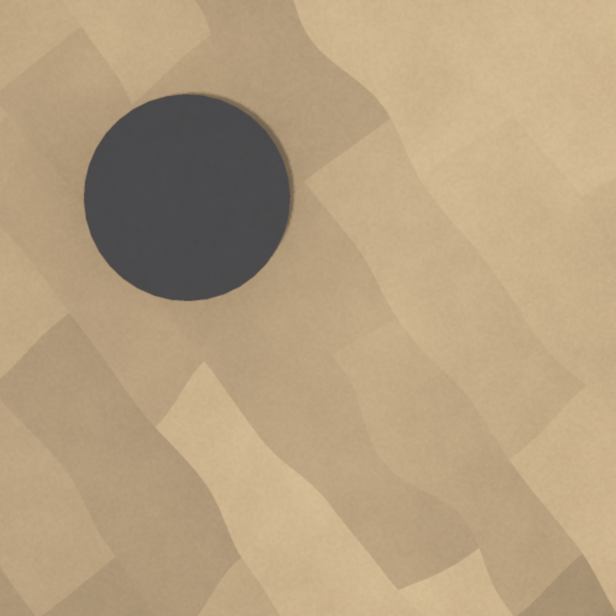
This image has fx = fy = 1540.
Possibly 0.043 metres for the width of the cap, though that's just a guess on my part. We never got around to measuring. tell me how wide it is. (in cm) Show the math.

Distance ≈ 28.8 cm
Endpoints: (84, 197), (289, 197)
Apparent size = 289 − 84 = 205 px
Real size = distance × apparent size ÷ focal length = 28.8 × 205 ÷ 1540 = 3.8 cm
